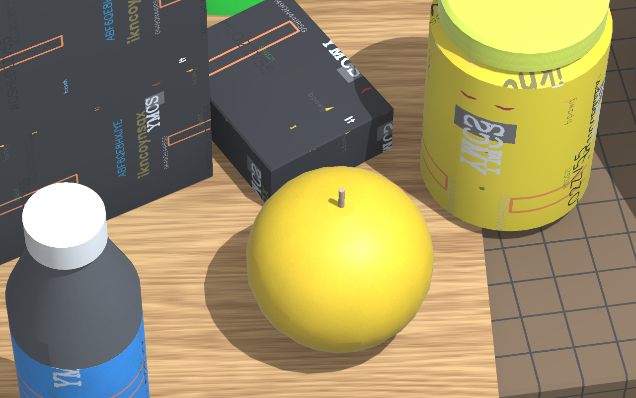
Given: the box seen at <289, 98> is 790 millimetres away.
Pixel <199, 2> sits 729 millimetres from the camera.
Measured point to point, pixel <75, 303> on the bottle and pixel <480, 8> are 161 millimetres apart.
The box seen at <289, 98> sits 790 millimetres from the camera.
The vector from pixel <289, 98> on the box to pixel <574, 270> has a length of 110 millimetres.
